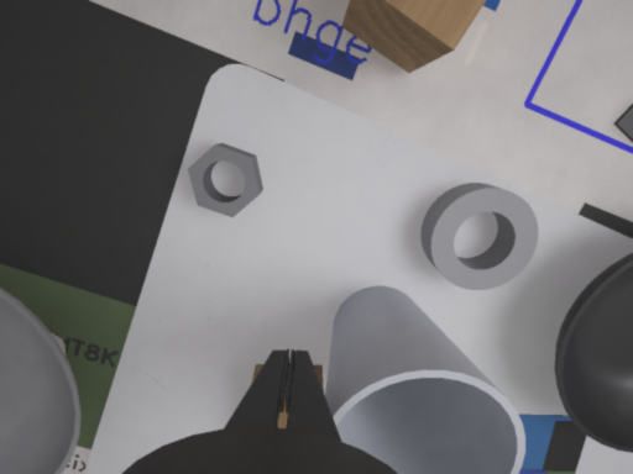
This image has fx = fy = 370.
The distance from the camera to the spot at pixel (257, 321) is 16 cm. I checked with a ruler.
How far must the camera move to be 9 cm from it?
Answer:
7 cm
